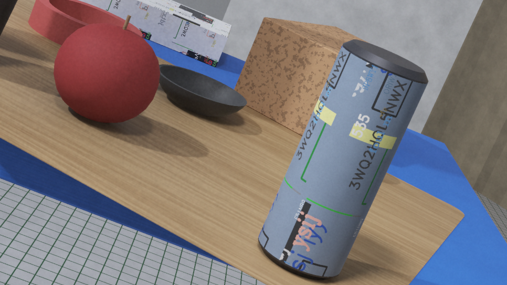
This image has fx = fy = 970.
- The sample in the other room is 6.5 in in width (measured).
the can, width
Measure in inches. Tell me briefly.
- 2 in
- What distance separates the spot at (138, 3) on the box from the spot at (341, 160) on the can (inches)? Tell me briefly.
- Close to 19.8 in.
